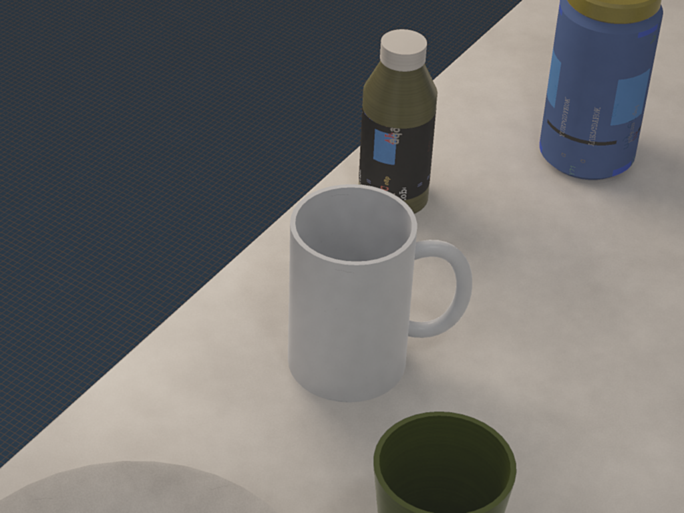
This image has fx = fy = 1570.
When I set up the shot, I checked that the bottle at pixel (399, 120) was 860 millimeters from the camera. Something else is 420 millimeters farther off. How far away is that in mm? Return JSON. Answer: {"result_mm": 1280}
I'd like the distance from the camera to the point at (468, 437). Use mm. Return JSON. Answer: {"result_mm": 675}
